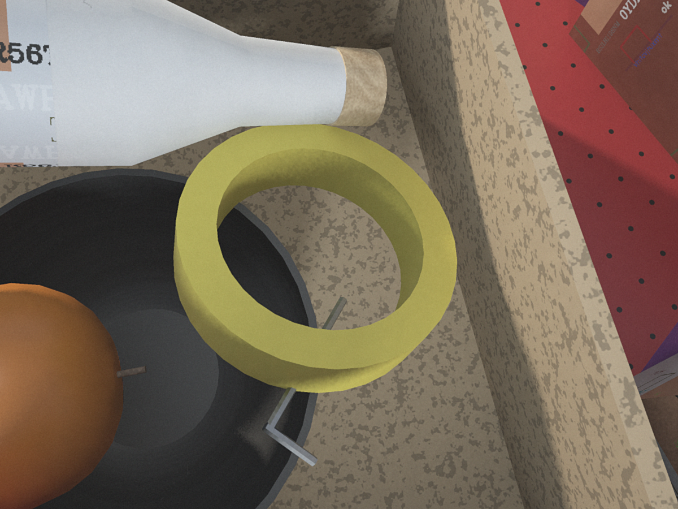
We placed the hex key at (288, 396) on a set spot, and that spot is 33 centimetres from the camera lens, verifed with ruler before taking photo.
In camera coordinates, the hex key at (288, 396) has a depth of 33 centimetres.
